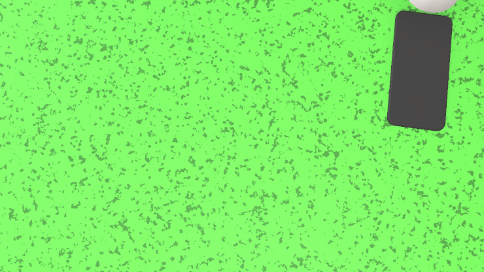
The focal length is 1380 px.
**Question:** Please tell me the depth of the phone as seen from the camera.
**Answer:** Close to 5.8 feet.

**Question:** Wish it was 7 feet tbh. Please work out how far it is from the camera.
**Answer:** Around 5.8 feet.

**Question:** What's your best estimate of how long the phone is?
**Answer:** close to 0.5 feet

